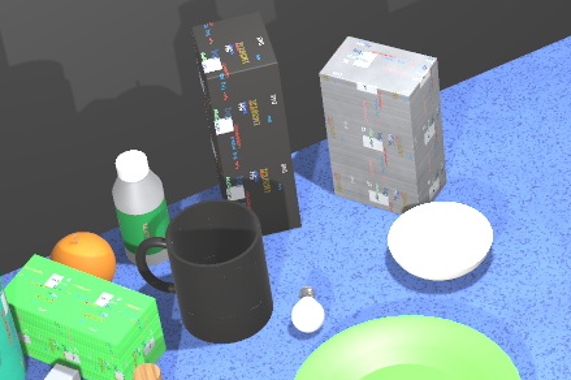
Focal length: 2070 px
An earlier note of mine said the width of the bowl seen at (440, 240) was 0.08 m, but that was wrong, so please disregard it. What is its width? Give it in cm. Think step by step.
Distance from the camera ~ 194.1 cm
Opposite edges: (388, 240), (491, 240)
Span in the image = 491 - 388 = 103 px
Physical span = distance from the camera * span in the image / focal length = 194.1 * 103 / 2070 = 9.7 cm
